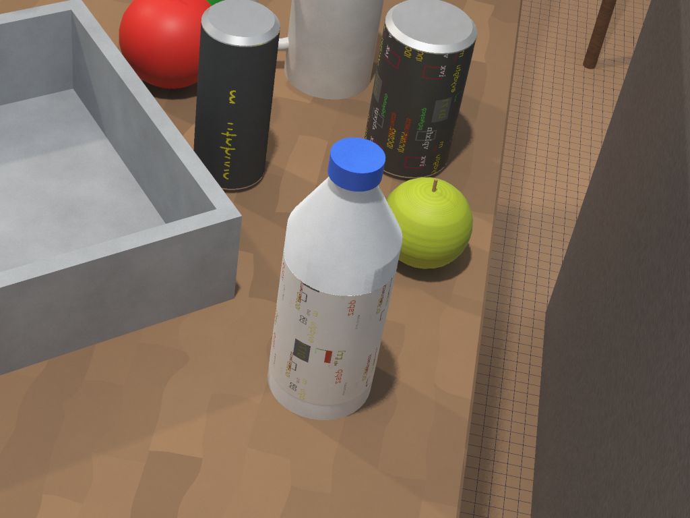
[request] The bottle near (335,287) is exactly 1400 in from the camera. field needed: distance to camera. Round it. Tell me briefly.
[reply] 1400 in can't be right. It looks like about 28 in.
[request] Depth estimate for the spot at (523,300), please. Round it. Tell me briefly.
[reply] Its depth is about 89 in.
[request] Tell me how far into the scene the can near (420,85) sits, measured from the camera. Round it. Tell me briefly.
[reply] It's about 36 in away.
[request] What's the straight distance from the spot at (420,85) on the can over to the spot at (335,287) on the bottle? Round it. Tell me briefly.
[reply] My estimate is 10 in.
